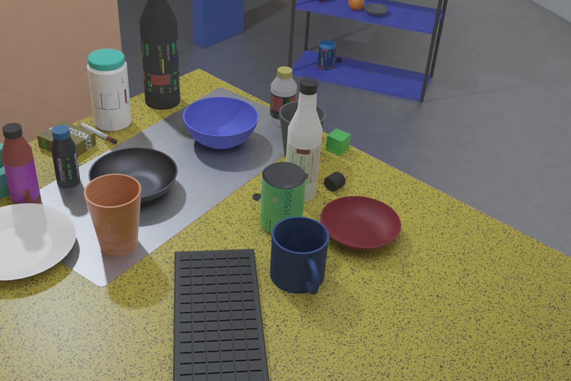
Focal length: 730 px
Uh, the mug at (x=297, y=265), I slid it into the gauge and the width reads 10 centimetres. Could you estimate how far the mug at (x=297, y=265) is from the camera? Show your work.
Physical span = 10.0 cm, as given
Edges: (270, 252), (326, 257)
Span in the image = √((326 − 270)² + (257 − 252)²) = 56 px
Depth = focal length × physical span / span in the image = 730 × 10.0 / 56 = 130.4 cm
